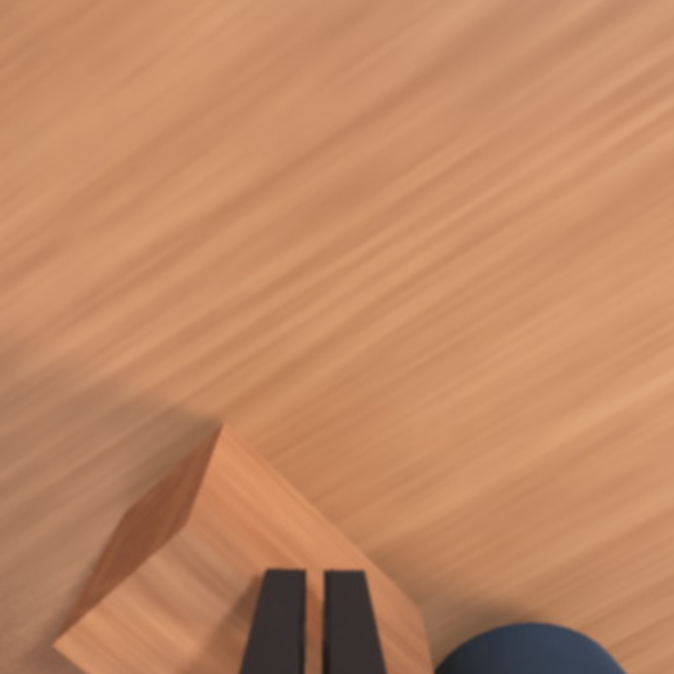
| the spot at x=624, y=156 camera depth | 176 mm |
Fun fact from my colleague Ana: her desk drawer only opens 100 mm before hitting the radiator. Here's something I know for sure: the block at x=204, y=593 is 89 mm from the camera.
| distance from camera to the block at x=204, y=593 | 89 mm |
